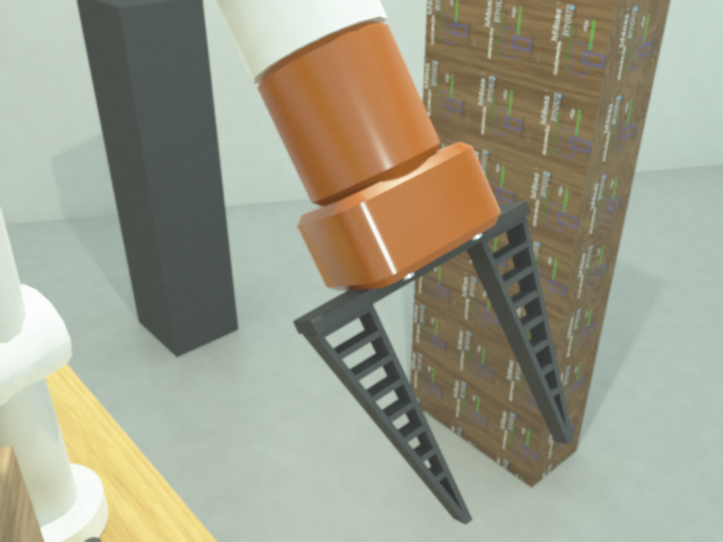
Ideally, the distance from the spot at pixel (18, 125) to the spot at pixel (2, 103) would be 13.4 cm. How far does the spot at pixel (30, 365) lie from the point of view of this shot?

53.1 cm.

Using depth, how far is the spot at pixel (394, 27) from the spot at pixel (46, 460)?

265 cm.

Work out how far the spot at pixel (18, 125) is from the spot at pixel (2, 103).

9.8 cm.

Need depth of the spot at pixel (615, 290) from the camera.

257.5 cm.

